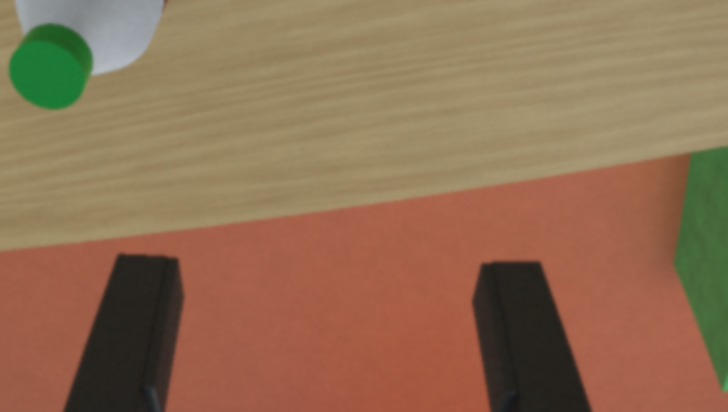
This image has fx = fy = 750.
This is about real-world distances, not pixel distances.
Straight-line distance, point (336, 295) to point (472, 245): 0.4 meters.
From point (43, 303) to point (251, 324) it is 0.62 meters.
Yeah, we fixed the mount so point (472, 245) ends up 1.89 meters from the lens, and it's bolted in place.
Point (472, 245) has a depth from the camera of 1.89 meters.
